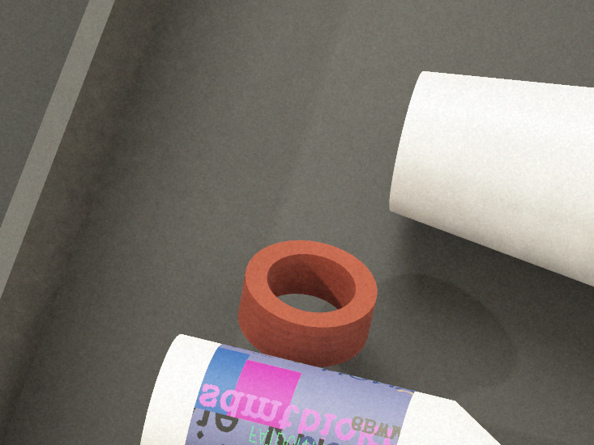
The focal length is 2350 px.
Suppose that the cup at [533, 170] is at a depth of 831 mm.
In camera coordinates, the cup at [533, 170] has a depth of 831 mm.
